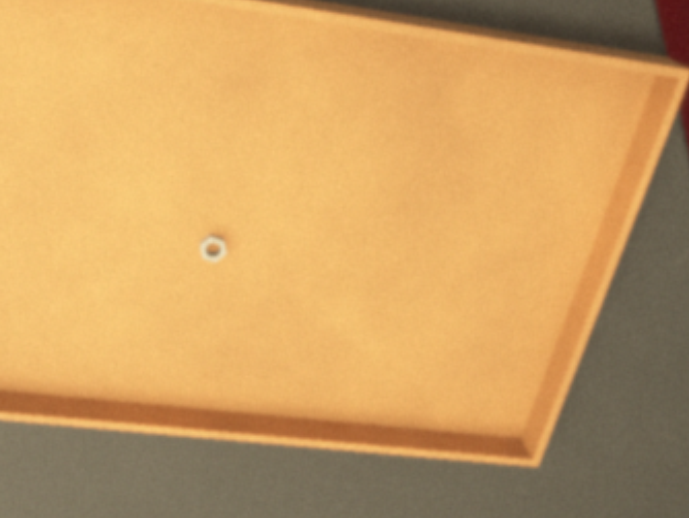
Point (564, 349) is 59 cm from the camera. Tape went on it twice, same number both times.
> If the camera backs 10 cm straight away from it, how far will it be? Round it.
69 cm.
